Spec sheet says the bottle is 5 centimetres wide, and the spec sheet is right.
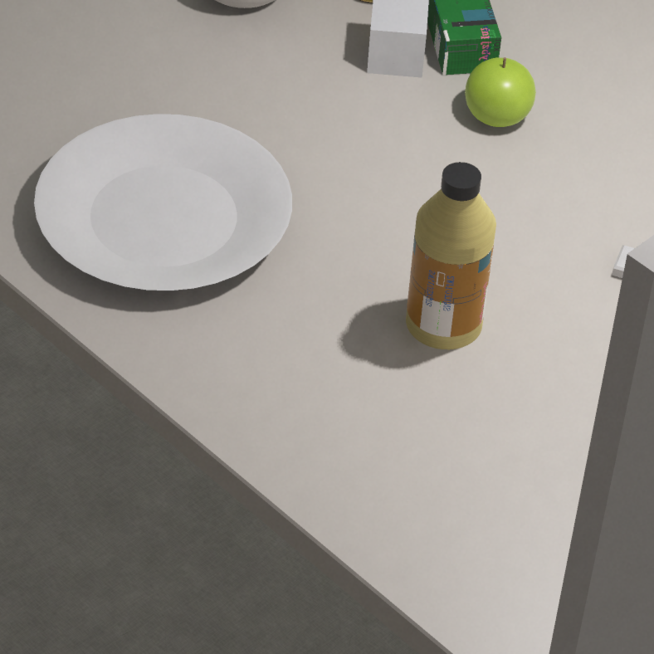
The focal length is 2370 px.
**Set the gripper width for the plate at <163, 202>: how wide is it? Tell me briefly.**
17 centimetres

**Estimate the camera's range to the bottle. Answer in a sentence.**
That's 150 centimetres.

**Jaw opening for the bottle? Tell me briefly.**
5 centimetres, as you mentioned.

